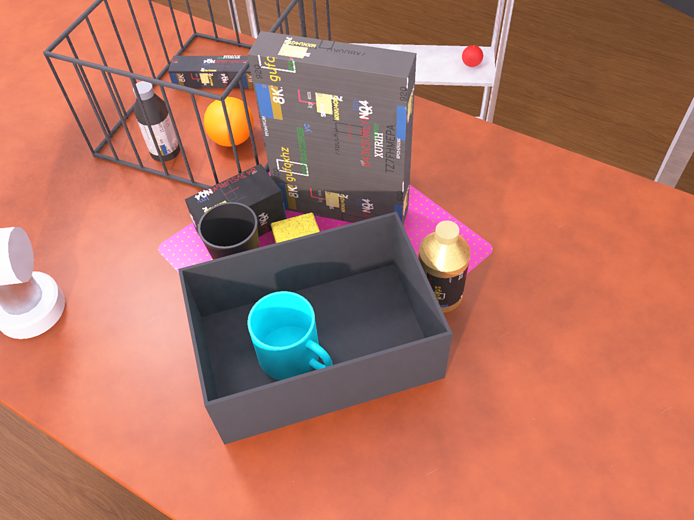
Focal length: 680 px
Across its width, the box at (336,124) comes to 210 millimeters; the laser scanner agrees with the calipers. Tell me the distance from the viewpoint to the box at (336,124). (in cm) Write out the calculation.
True size = 21.0 cm (as stated)
Opposite edges: (261, 124), (412, 132)
Size in the image = sqrt((412 - 261)**2 + (132 - 124)**2) = 151 px
Distance = focal length * true size / size in the image = 680 * 21.0 / 151 = 94.6 cm
